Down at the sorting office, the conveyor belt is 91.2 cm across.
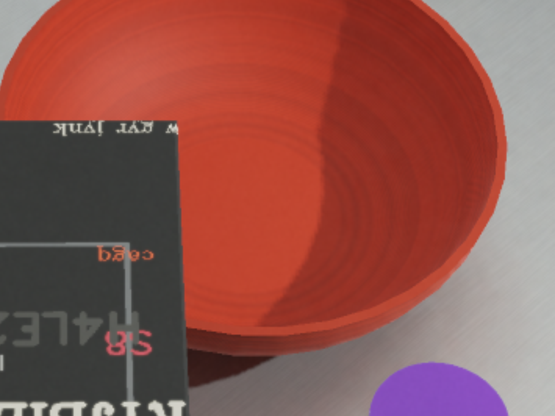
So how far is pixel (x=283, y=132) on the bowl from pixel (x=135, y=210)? Approx. 24.4 cm.
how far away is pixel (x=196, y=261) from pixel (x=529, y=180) Approx. 12 cm.
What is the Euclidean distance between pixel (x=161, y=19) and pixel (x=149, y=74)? Approx. 1.9 cm.
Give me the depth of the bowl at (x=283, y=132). Approx. 68.5 cm.
